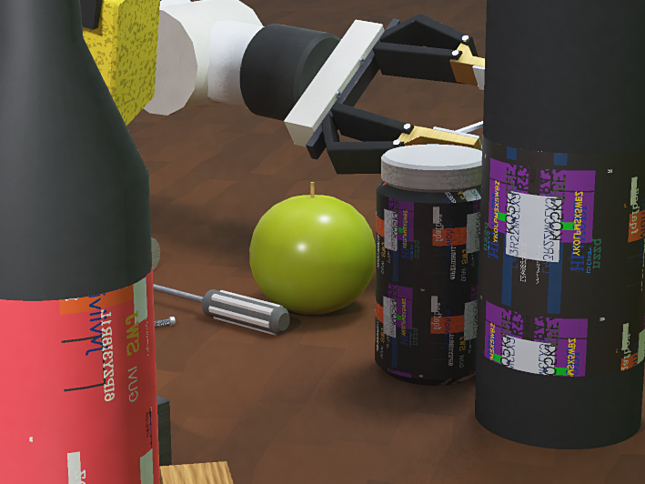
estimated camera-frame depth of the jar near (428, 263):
0.814 m.
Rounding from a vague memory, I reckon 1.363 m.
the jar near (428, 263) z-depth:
0.814 m.
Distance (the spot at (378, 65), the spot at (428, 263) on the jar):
0.28 m.
